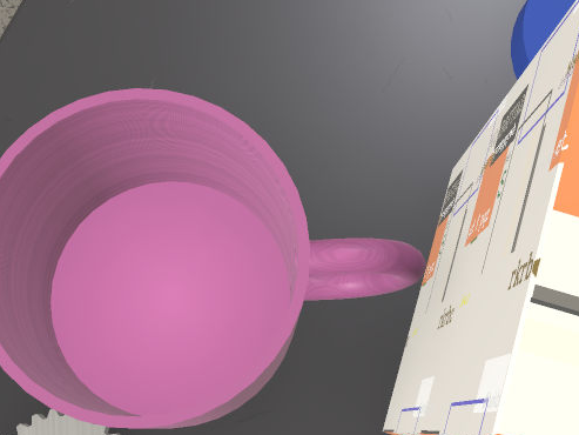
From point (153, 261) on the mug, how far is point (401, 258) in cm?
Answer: They're about 11 centimetres apart.
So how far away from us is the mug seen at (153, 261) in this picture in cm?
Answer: Its depth is about 37 centimetres.
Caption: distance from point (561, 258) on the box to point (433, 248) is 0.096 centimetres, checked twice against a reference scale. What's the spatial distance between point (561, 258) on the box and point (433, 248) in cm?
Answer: Roughly 17.4 centimetres. The 0.096 centimetres figure must have the wrong number or unit.
